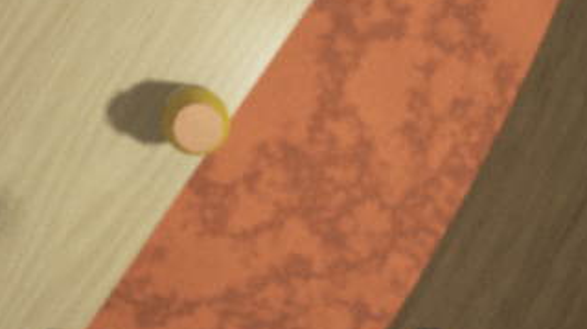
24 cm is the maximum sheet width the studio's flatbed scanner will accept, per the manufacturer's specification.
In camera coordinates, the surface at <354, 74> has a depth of 50 cm.
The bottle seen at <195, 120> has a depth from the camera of 36 cm.
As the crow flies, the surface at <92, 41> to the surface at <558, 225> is 144 cm.
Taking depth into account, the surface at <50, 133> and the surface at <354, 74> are 26 cm apart.
